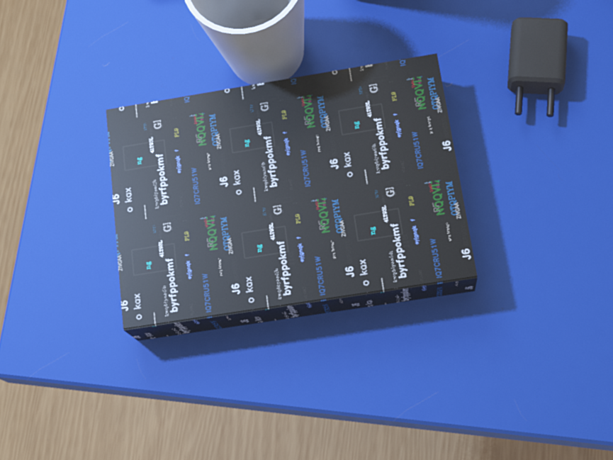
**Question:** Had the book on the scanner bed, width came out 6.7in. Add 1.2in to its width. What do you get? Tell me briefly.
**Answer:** It works out to 7.9in.

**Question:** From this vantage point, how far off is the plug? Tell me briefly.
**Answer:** Depth: 29.5in.

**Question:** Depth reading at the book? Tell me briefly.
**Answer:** It's 28.9in away.

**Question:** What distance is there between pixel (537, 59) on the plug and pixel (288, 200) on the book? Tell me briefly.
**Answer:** Straight line: 8.1in.

